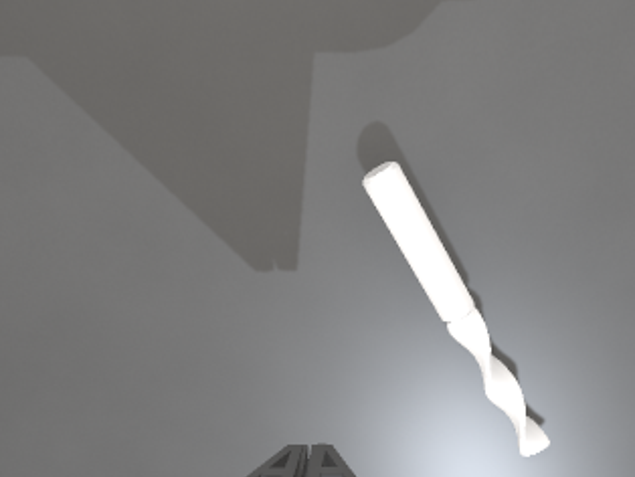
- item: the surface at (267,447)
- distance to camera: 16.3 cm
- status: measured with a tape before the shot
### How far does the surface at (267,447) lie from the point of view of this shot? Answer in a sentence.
In camera coordinates, the surface at (267,447) has a depth of 16.3 cm.

